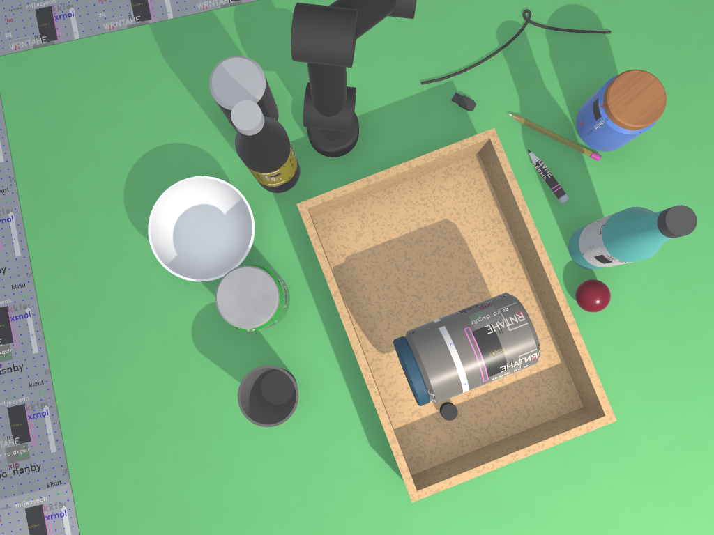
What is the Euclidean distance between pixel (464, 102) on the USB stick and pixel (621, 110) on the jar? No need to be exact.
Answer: 8 inches.
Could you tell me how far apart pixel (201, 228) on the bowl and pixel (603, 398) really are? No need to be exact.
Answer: 22 inches.
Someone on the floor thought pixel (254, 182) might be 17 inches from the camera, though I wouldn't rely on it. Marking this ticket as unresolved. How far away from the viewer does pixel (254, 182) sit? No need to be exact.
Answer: 33 inches.
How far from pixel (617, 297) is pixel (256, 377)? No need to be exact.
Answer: 19 inches.
